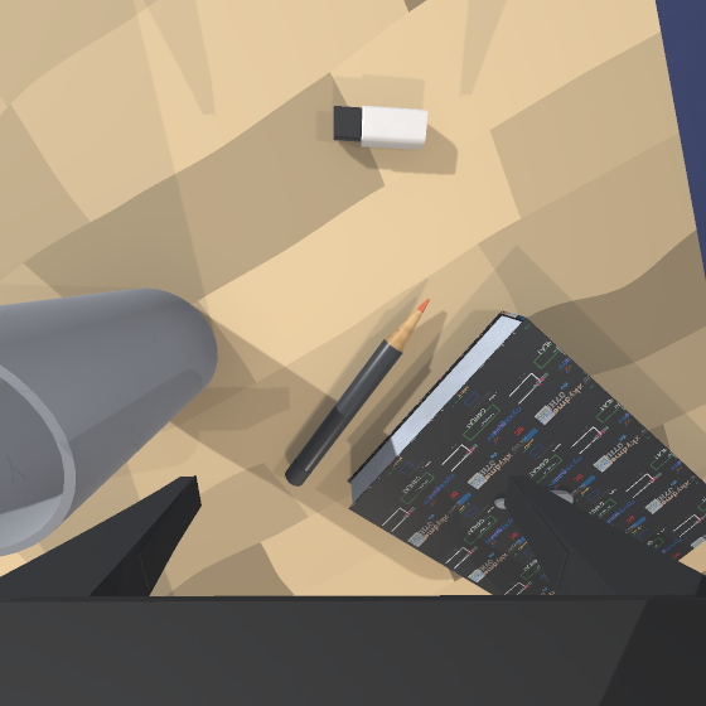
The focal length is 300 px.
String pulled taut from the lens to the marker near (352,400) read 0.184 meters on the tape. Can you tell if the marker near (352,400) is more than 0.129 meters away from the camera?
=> yep
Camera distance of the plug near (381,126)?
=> ~0.146 meters
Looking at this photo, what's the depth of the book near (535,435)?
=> ~0.184 meters
